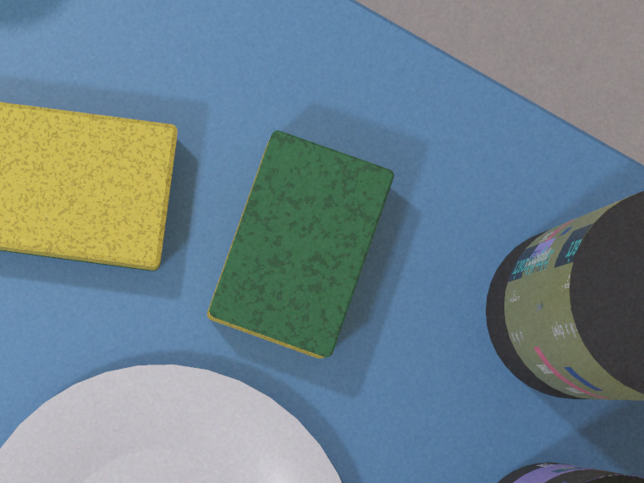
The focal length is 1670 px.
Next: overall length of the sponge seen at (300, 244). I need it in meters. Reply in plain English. Roughly 0.087 m.
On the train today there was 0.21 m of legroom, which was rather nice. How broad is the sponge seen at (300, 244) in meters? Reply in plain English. The sponge seen at (300, 244): about 0.056 m.
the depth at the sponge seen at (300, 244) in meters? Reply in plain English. Approximately 0.714 m.
